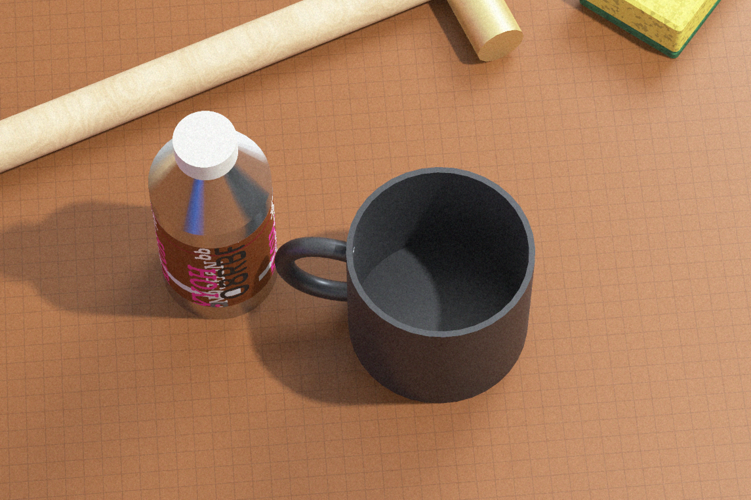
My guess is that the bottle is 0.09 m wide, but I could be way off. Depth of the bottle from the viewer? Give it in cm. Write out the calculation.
Actual span ≈ 5.8 cm
Opposite edges: (154, 223), (273, 206)
Apparent span = √((273 − 154)² + (223 − 206)²) = 120 px
Focal length ≈ 2810 px
Distance from the camera = focal length × actual span ÷ apparent span = 2810 × 5.8 ÷ 120 = 135.8 cm
